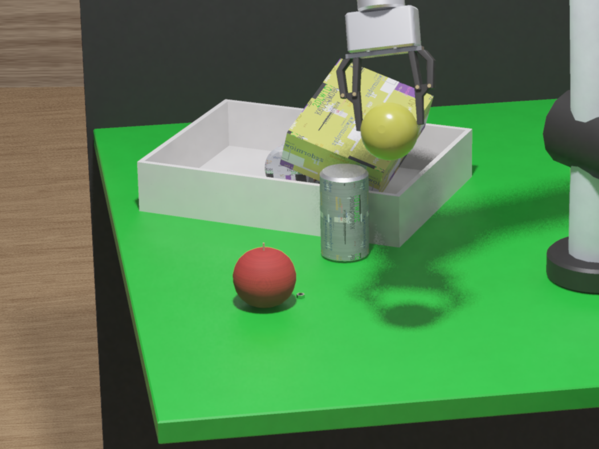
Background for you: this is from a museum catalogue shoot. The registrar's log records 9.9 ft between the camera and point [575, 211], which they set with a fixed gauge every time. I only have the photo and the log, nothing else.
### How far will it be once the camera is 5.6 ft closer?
4.3 ft.

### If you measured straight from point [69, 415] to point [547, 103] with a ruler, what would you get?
About 4.5 ft.

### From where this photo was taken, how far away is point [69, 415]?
About 15.3 ft.

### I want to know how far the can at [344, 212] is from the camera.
About 10.2 ft.

